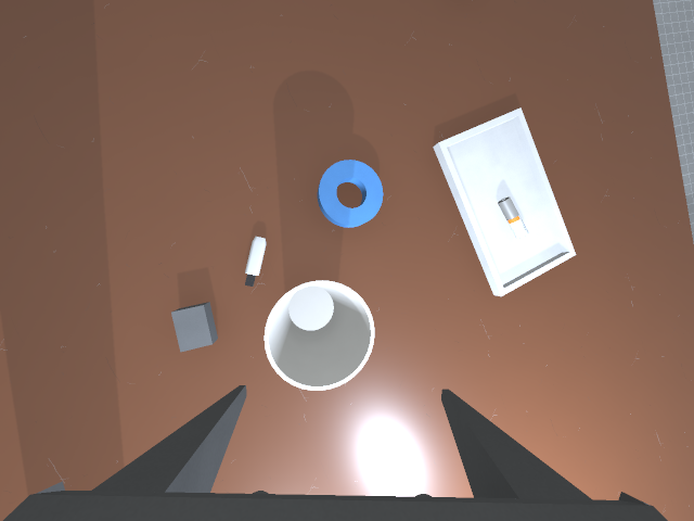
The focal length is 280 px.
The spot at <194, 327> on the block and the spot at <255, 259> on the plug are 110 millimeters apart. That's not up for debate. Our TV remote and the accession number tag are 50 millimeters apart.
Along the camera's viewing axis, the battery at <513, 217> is 438 millimeters out.
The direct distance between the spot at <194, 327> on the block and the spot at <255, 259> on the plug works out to 110 millimeters.
